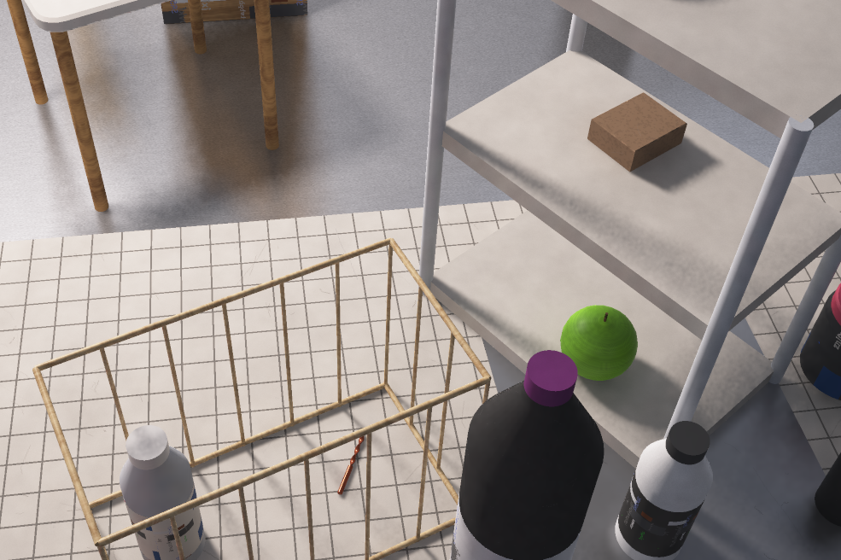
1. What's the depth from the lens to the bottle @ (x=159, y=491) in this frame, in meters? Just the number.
0.787
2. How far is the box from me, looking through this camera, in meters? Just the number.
0.884
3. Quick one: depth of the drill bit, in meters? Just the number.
0.933
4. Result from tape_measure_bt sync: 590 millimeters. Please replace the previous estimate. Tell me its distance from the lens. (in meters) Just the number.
0.59
